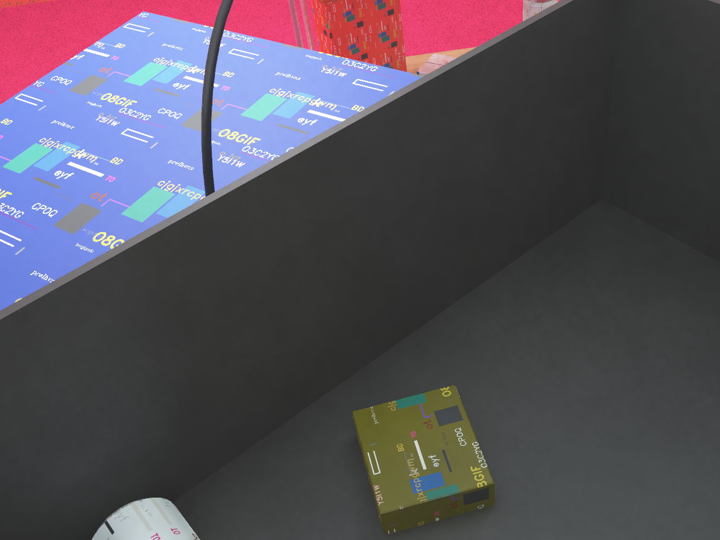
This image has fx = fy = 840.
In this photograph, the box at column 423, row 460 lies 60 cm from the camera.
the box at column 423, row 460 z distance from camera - 60 cm
